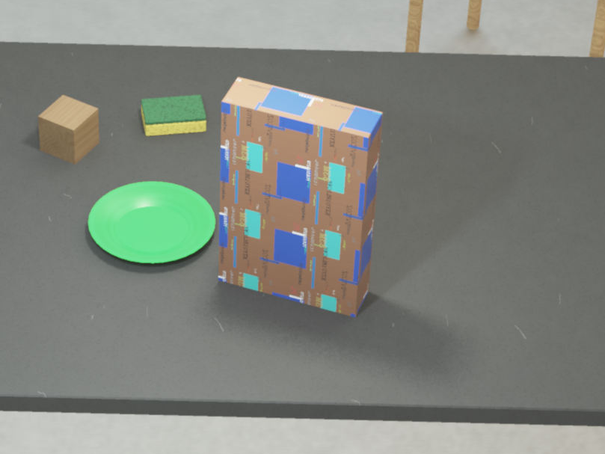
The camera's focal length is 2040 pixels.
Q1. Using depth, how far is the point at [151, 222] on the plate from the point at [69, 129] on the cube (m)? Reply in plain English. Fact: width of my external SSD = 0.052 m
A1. Estimated: 0.19 m.

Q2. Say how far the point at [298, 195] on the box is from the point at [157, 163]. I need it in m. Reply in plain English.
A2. I get 0.39 m.

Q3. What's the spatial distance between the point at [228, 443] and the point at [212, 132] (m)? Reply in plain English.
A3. About 0.78 m.

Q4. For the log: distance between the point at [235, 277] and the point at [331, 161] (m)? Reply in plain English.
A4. 0.26 m

